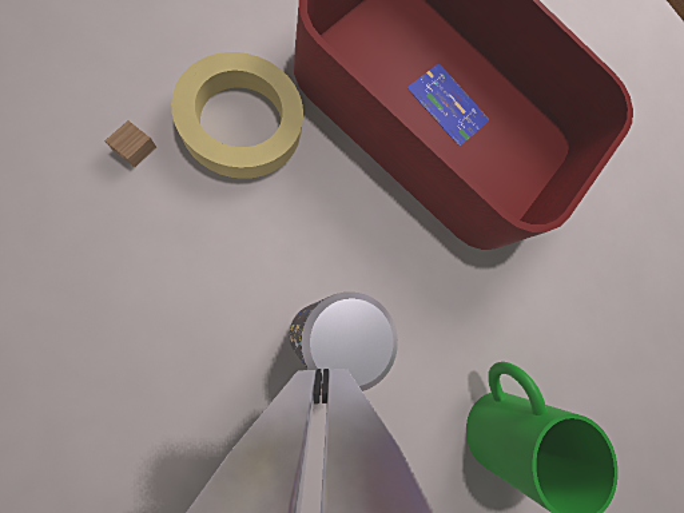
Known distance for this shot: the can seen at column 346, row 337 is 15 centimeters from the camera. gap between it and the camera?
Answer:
15 centimeters
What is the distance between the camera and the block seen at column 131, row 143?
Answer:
24 centimeters
